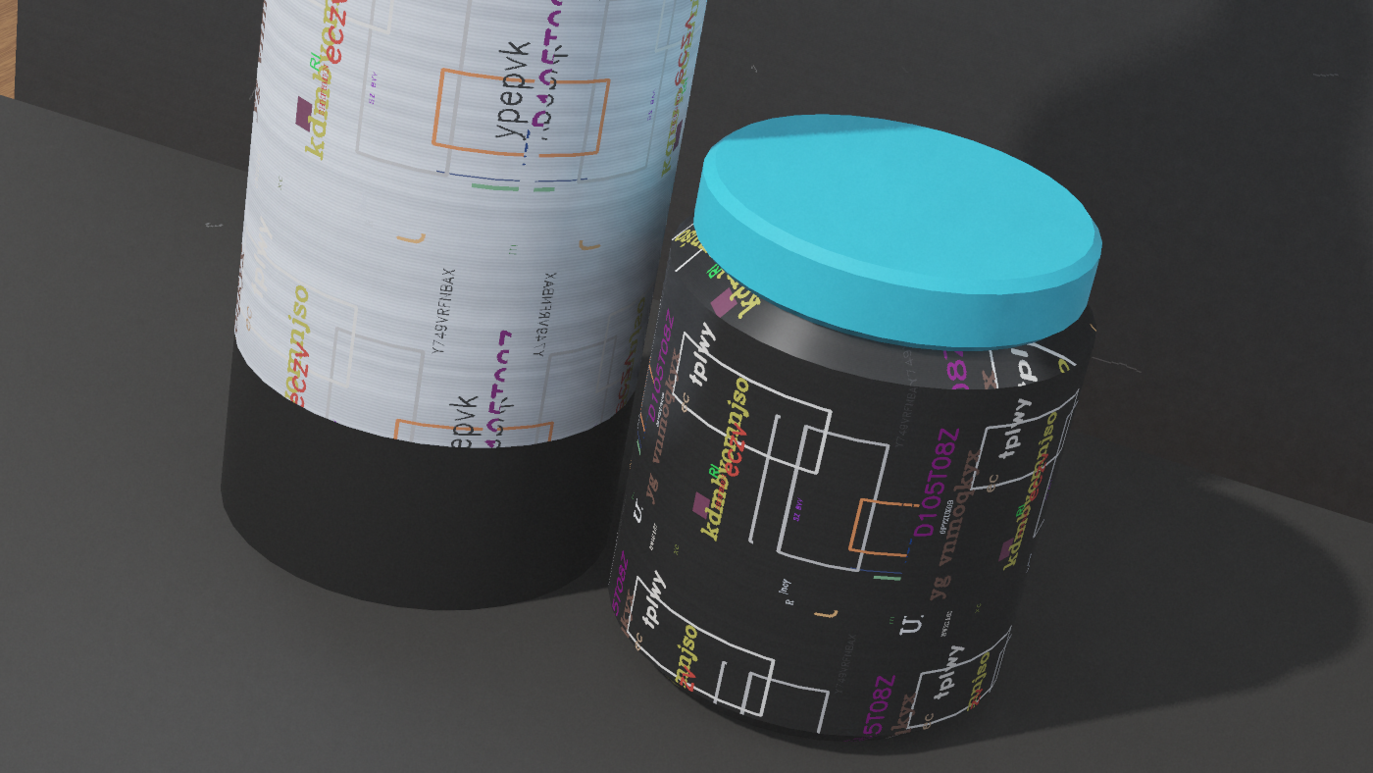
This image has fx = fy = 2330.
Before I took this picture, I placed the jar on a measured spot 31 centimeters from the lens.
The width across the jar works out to 6 centimeters.
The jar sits 31 centimeters from the camera.
